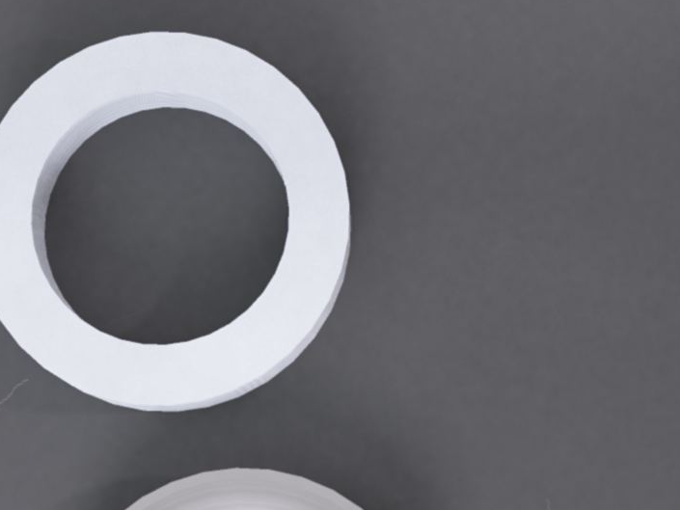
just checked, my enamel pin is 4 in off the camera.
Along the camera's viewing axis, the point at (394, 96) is 25.4 in out.
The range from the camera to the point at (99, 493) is 24.8 in.
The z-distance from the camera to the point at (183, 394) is 24 in.
